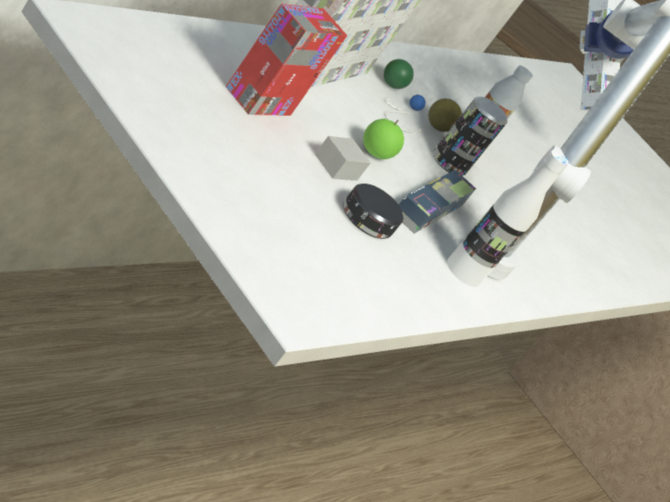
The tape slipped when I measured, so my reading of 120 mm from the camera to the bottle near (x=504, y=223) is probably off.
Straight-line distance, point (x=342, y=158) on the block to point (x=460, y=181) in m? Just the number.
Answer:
0.25
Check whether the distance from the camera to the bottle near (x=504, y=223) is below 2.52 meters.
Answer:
Yes
